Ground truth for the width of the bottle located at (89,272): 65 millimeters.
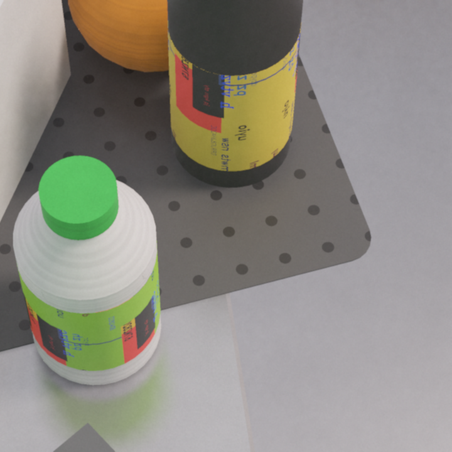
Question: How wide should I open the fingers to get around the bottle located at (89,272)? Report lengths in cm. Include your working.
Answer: Physical span = 6.5 cm (your figure)
Answer: 6.5 cm
